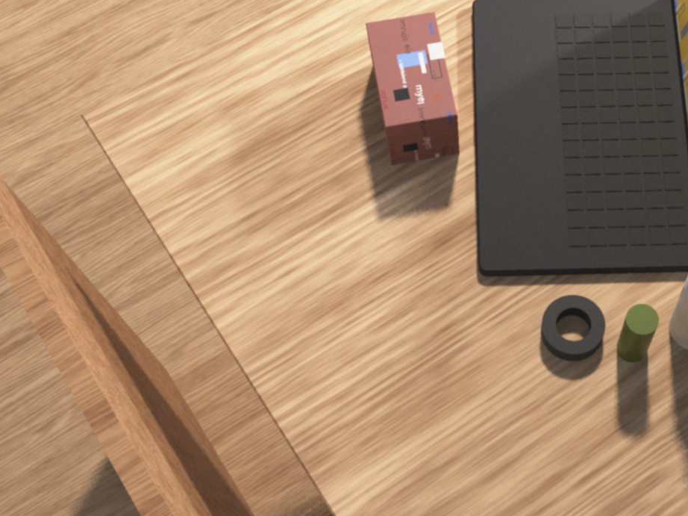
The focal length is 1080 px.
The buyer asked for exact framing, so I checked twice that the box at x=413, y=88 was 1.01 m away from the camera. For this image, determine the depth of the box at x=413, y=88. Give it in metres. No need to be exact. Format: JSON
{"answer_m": 1.01}
